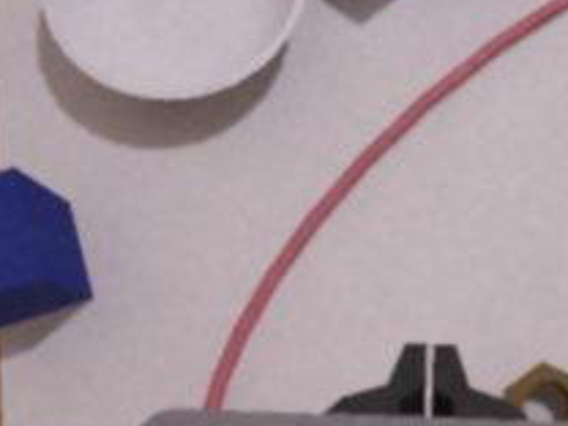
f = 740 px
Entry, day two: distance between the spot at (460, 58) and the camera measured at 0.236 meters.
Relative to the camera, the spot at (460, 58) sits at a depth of 0.236 meters.
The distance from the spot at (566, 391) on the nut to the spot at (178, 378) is 0.113 meters.
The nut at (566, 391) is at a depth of 0.194 meters.
